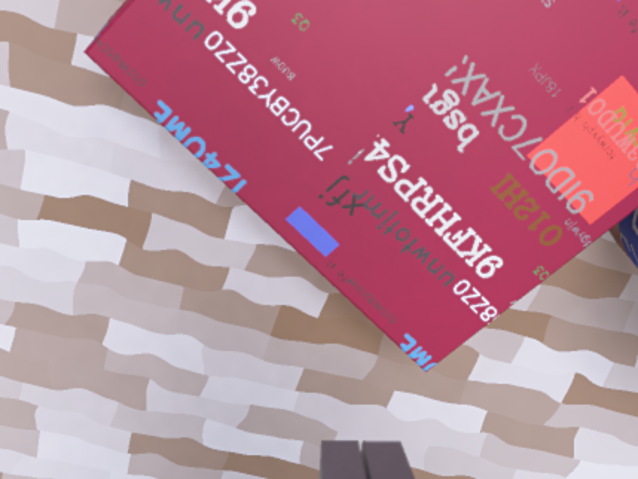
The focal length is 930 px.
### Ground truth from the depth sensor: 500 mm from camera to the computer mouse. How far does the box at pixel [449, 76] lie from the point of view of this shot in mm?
222 millimeters

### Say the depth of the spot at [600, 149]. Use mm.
231 millimeters

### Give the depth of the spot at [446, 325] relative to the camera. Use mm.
248 millimeters

